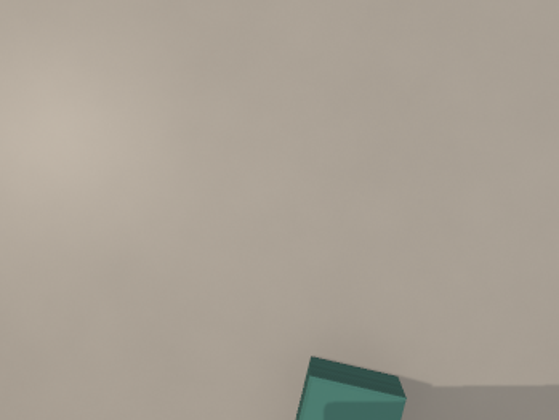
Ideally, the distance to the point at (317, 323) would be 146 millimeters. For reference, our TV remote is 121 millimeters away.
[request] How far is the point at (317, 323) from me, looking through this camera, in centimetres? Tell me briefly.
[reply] The depth of the point at (317, 323) is 18.4 centimeters.
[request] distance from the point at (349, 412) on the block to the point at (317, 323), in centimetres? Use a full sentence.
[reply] In the real scene, the point at (349, 412) on the block and the point at (317, 323) are separated by 3.3 centimeters, point to point.
